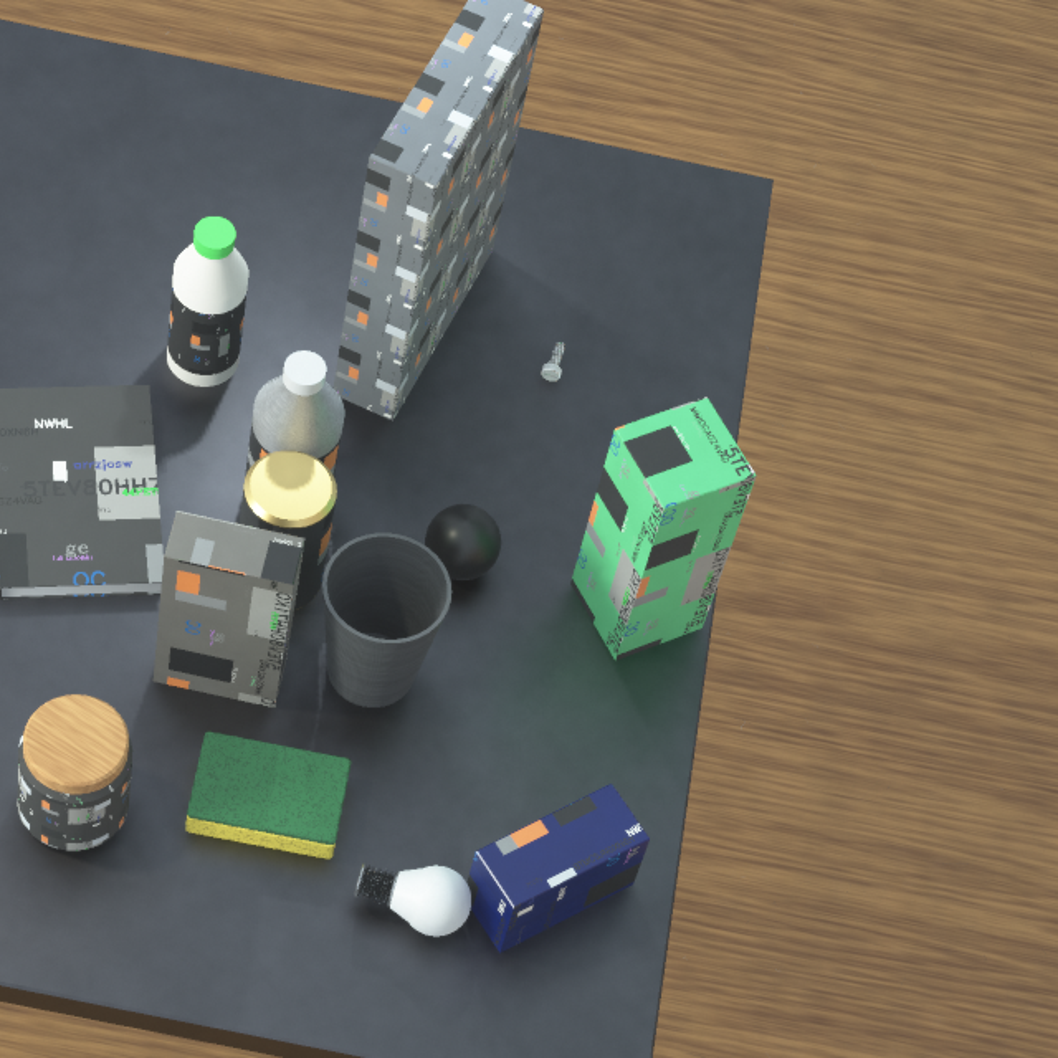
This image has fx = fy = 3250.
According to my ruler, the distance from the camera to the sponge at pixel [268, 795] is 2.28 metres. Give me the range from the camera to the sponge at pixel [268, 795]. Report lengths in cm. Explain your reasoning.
Depth ≈ 228.0 cm, as given
No estimate is needed, so the answer is 228.0 cm.
